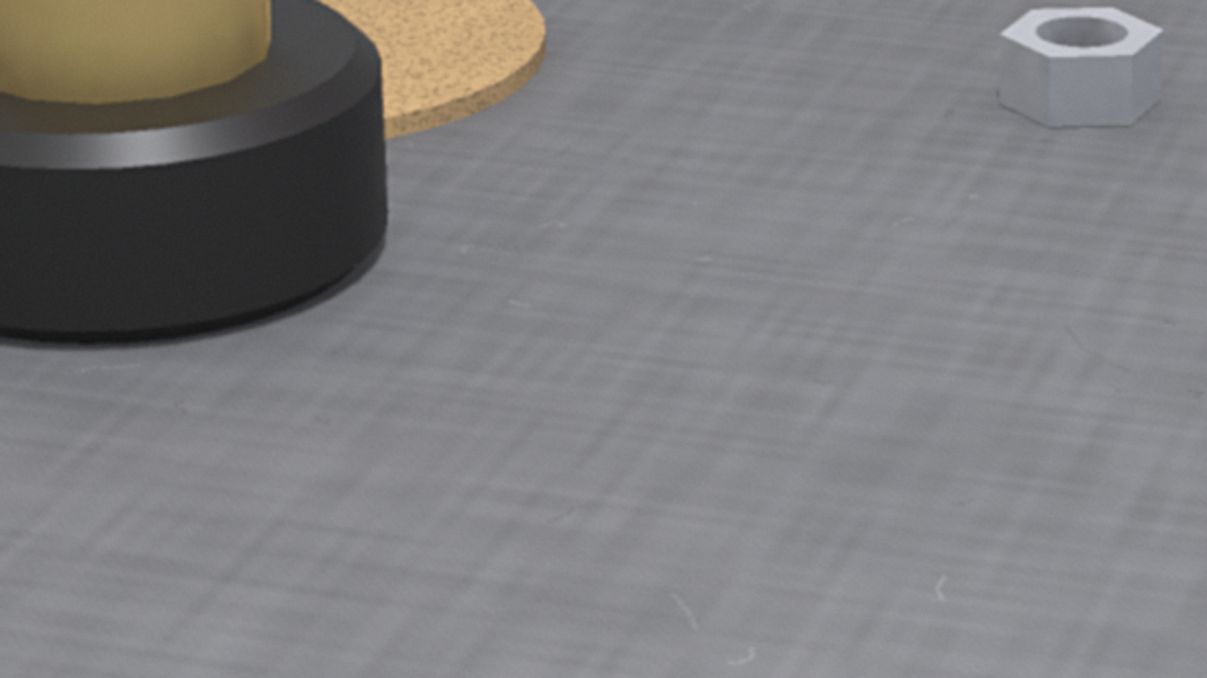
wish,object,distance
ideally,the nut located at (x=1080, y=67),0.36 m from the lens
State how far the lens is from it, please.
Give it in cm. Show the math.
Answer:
Actual size: about 2.9 cm
Edges: (1000, 67), (1160, 67)
Size in the image = 1160 - 1000 = 160 px
Focal length: about 4040 px
Depth = focal length * actual size / size in the image = 4040 * 2.9 / 160 = 73.2 cm
